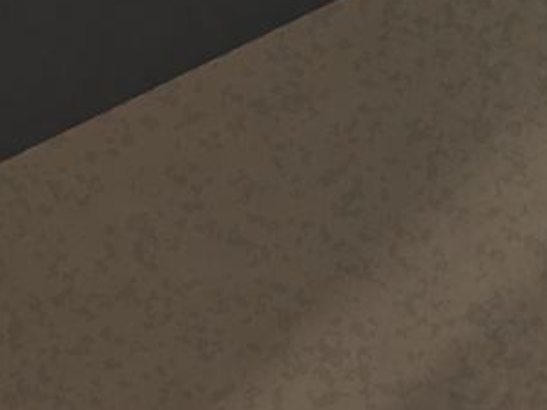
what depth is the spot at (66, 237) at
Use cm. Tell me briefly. Around 91 centimeters.
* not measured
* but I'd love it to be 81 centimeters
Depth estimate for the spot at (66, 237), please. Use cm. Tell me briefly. Depth: 91 centimeters.
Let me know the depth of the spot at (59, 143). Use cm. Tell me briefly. The depth is 91.8 centimeters.
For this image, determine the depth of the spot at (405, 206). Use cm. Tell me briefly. 91.5 centimeters, roughly.
